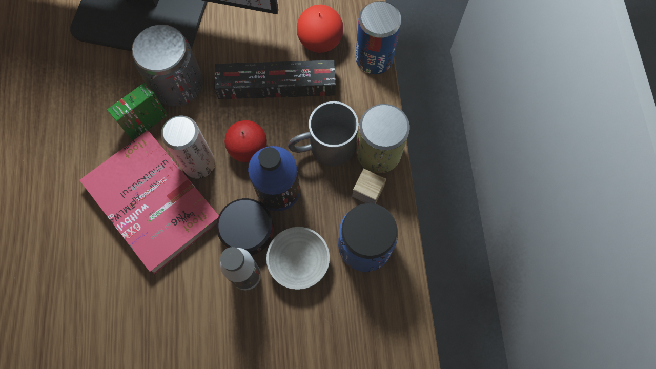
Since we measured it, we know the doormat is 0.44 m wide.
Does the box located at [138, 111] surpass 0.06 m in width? yes
